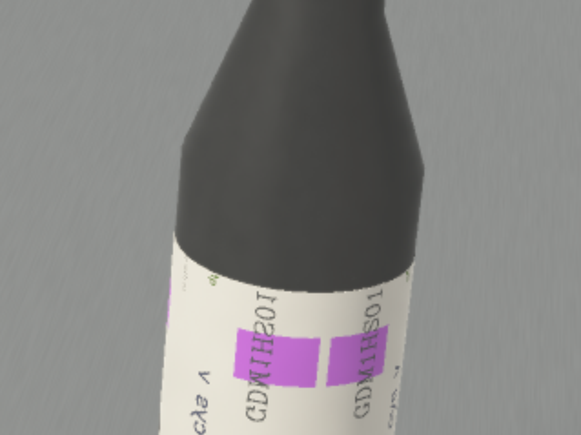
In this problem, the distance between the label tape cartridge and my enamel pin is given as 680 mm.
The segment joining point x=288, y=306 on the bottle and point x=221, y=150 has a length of 41 mm.
